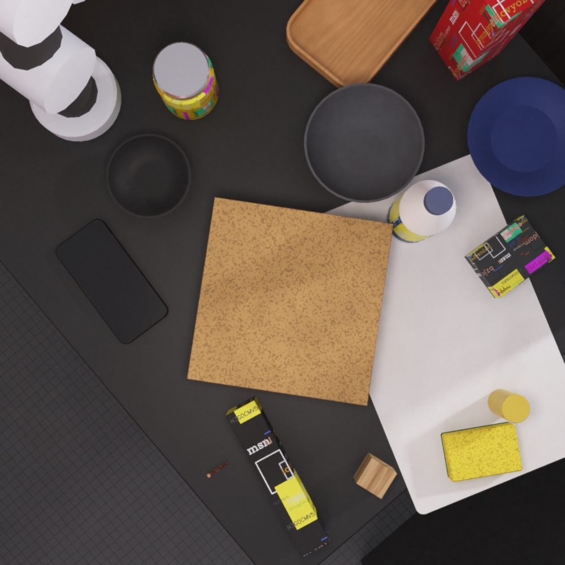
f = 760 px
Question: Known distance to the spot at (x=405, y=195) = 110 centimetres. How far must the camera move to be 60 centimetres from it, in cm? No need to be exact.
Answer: It works out to 50 centimetres.

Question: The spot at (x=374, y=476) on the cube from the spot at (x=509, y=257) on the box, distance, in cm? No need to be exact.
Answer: 42 centimetres

